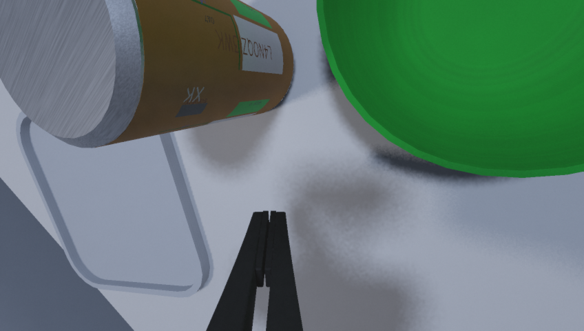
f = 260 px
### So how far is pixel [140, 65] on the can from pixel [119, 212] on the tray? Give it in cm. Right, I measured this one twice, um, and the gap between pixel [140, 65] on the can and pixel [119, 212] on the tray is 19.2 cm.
19.2

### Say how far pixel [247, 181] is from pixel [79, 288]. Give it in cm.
36.7

